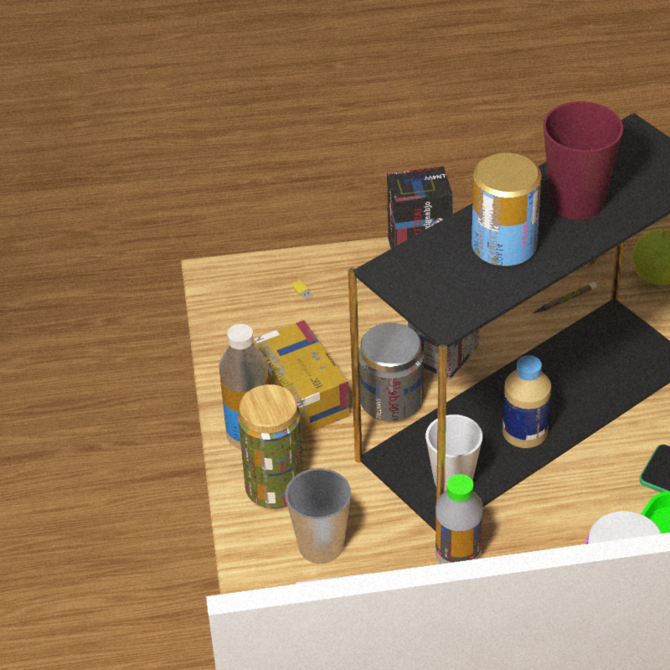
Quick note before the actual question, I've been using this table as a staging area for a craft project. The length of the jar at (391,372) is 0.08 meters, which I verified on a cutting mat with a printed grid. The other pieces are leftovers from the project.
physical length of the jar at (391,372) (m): 0.08
